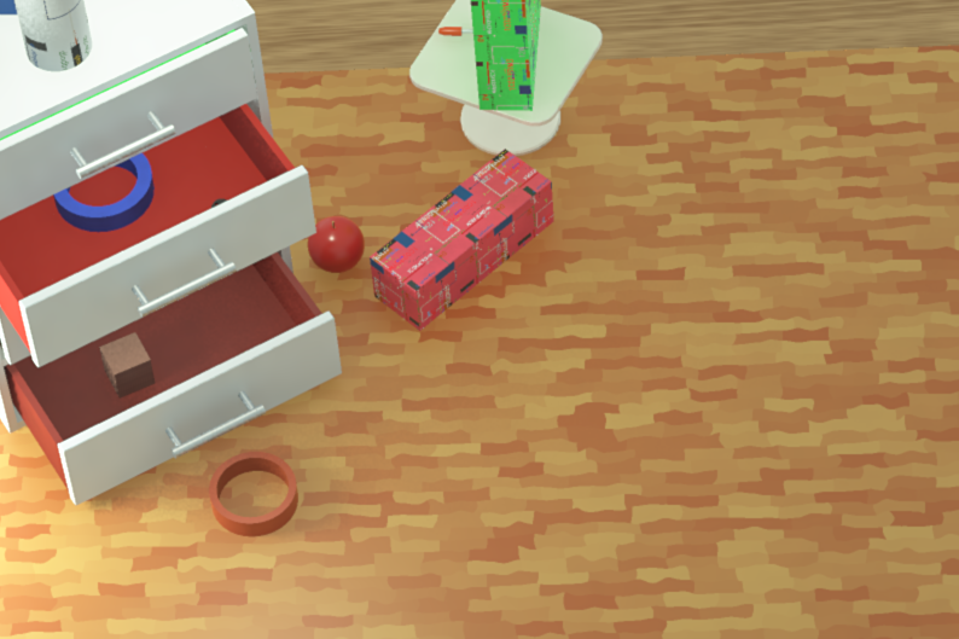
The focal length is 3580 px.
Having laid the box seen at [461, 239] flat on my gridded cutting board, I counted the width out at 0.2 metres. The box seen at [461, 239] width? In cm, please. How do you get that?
Real size = 20.0 cm (from the question)
Answer: 20.0 cm
